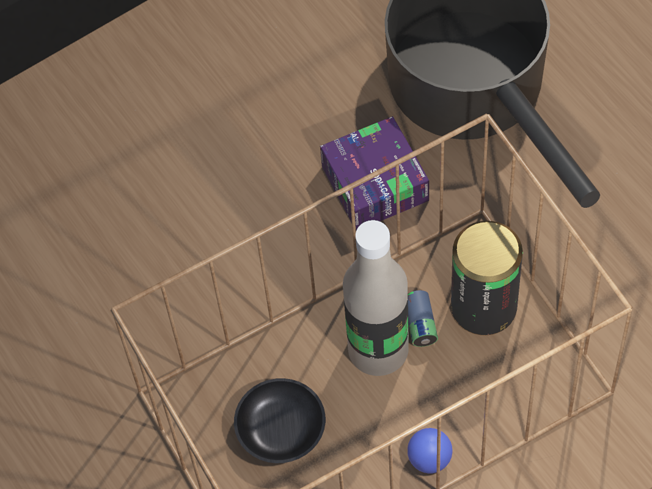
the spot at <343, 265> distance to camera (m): 1.85
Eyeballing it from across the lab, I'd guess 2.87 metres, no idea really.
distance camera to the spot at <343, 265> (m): 1.85
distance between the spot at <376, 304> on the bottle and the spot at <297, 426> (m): 0.18
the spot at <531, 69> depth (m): 1.85
